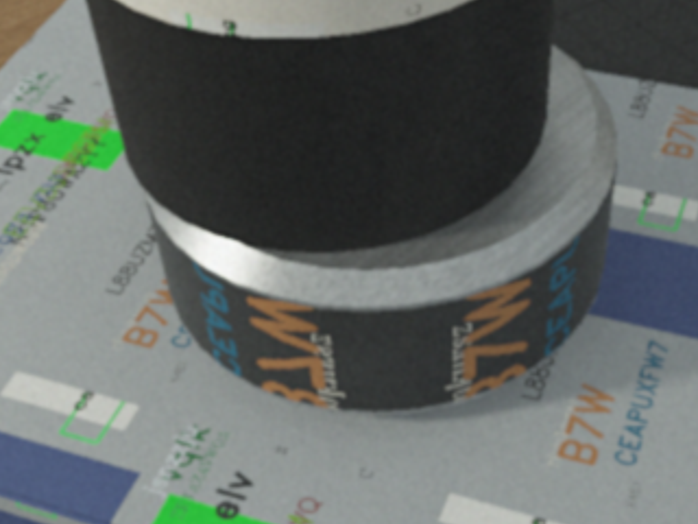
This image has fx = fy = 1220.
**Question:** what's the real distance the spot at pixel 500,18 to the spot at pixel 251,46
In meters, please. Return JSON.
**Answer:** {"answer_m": 0.036}

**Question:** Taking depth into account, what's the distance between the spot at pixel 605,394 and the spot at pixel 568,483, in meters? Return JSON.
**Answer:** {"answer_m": 0.021}

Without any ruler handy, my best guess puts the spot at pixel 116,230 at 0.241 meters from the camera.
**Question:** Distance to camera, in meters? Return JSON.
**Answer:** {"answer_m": 0.253}

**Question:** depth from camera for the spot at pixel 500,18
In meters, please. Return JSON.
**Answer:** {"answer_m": 0.176}

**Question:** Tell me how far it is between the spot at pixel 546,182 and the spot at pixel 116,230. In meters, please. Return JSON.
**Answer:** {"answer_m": 0.096}

